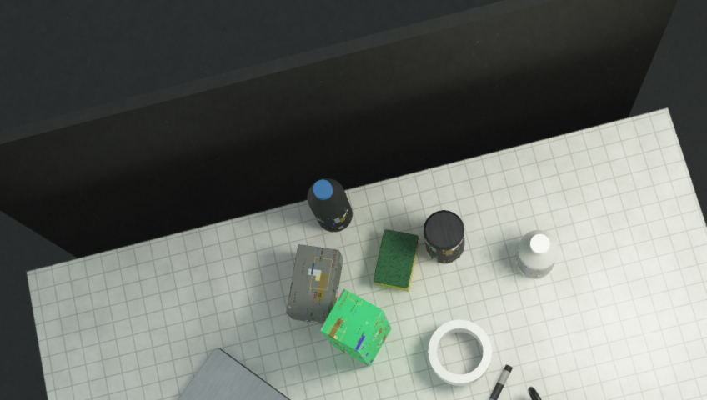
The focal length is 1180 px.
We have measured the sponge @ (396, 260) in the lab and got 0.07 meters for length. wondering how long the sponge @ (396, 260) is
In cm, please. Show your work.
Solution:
Physical size = 7.0 cm, as given
So the length is 7.0 cm.
